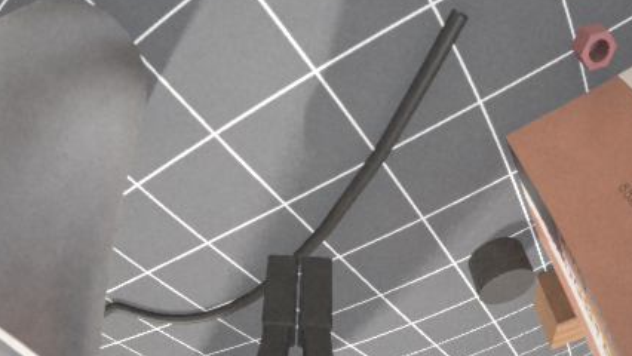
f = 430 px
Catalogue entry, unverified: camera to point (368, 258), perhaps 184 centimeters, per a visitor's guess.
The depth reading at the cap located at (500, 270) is 17 centimeters.
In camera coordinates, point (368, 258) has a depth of 18 centimeters.
